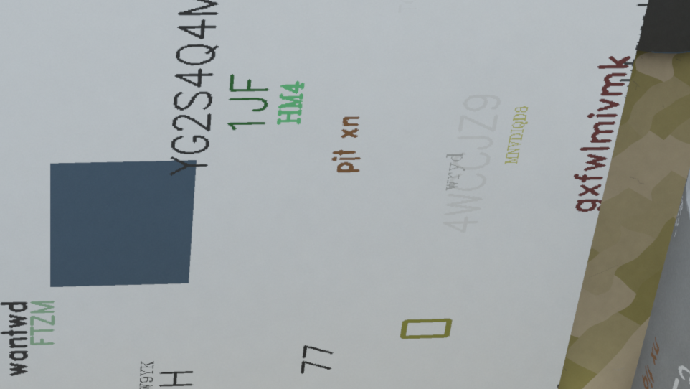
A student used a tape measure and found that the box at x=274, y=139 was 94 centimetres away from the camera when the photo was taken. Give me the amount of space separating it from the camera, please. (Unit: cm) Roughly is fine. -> 94
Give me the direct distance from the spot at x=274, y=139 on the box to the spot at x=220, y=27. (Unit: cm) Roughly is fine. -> 6
